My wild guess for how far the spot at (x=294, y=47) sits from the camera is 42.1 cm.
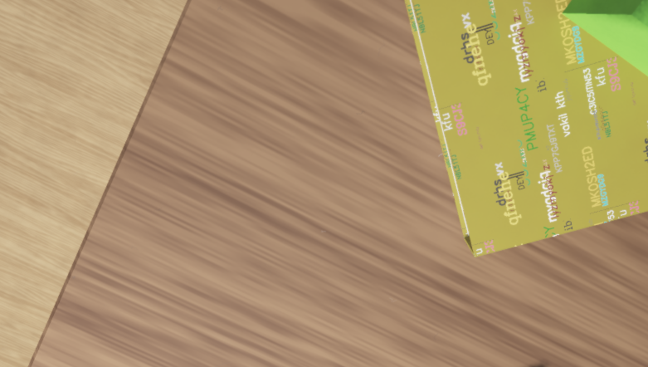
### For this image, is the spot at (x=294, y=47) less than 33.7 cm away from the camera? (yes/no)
Yes

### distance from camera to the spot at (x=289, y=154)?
24.2 cm

